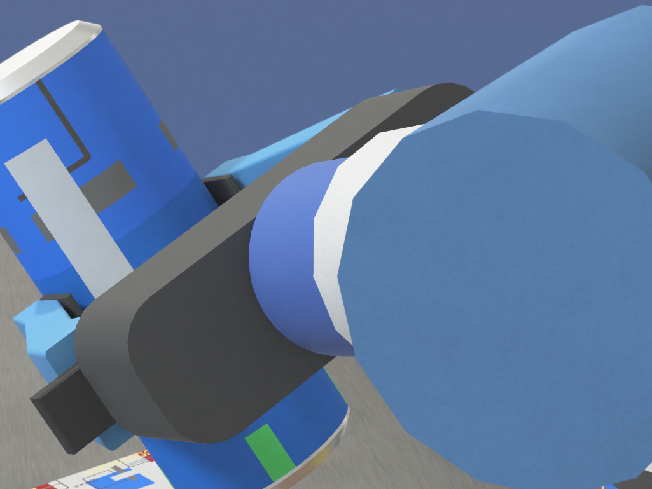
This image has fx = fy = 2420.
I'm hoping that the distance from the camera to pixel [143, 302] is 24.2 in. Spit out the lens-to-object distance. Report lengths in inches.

About 20.9 in

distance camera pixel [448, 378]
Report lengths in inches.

About 16.6 in

